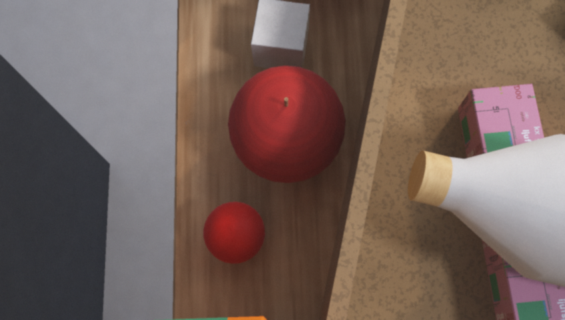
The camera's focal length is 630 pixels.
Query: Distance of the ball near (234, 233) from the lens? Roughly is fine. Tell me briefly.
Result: 42 centimetres, roughly.
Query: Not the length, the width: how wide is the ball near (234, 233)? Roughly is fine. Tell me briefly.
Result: Something like 4 centimetres.
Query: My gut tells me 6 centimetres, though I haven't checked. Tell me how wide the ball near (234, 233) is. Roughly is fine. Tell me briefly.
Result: Close to 4 centimetres.
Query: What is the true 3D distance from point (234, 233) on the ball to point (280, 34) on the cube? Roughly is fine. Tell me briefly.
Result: roughly 15 centimetres
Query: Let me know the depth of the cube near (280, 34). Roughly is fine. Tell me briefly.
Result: About 46 centimetres.
